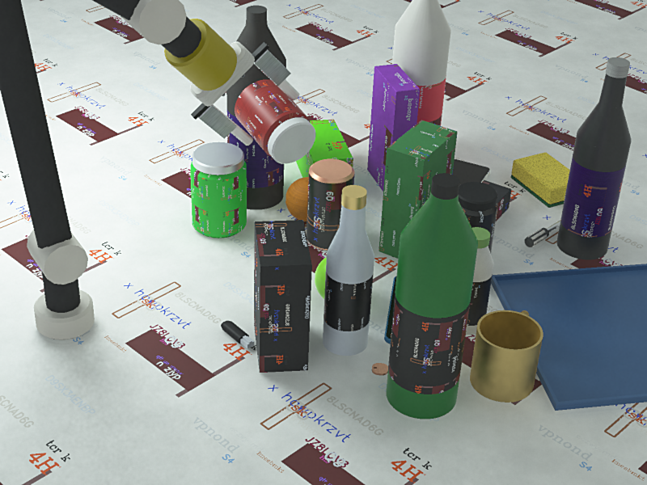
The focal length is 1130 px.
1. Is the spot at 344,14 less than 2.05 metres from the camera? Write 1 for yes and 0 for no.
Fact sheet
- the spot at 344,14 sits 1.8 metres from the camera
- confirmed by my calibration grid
1
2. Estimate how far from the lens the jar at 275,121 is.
1.1 metres
